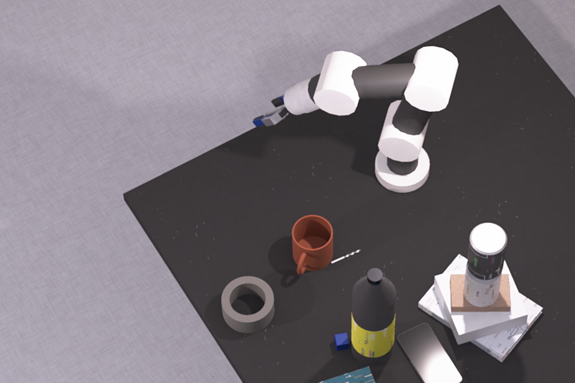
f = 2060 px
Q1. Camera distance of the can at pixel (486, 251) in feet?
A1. Roughly 13.3 feet

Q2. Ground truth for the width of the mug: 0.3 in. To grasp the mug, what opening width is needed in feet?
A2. I think there's been a mix-up: it looks like 0.3 feet, not 0.3 in.

